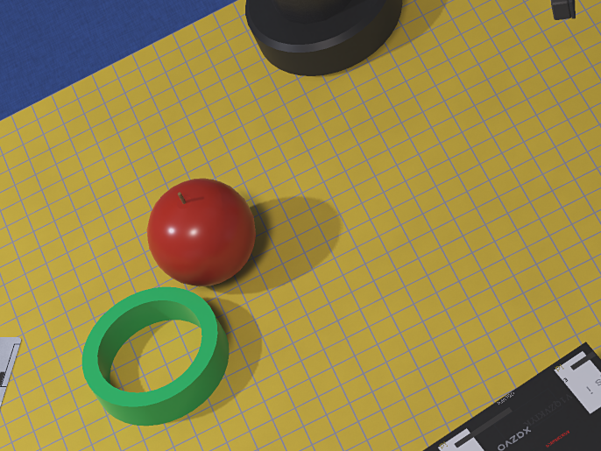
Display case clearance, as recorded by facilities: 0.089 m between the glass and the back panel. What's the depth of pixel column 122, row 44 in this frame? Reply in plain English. Pixel column 122, row 44 has a depth from the camera of 3.54 m.
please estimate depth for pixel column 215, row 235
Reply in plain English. The z-distance from the camera to pixel column 215, row 235 is 1.96 m.
